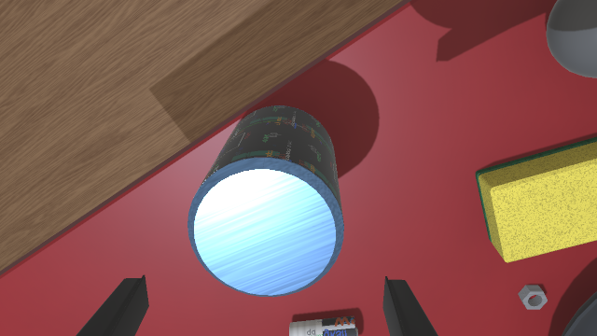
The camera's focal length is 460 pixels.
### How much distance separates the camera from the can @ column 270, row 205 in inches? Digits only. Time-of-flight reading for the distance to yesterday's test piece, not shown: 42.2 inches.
8.2

